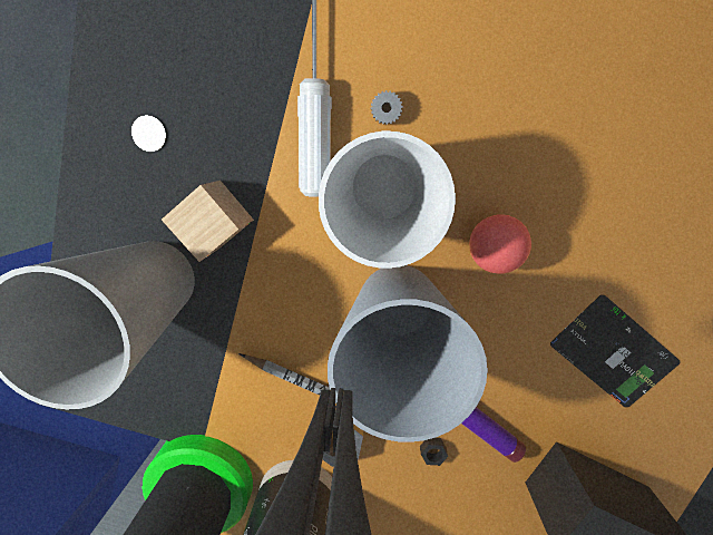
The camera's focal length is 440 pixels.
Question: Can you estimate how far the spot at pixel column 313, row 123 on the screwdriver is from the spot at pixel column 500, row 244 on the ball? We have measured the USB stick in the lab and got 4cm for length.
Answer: 14.2cm

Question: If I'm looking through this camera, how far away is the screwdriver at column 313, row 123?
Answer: 28cm

